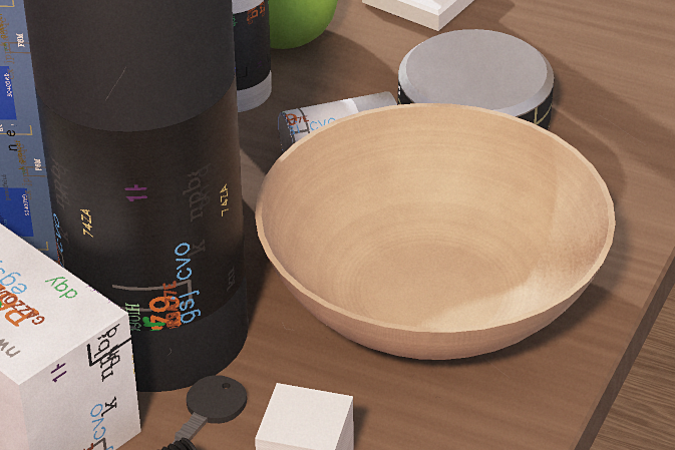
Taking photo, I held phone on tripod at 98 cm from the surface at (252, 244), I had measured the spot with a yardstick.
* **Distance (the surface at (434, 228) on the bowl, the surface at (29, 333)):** 25 cm
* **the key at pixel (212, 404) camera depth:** 89 cm
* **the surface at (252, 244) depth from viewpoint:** 98 cm
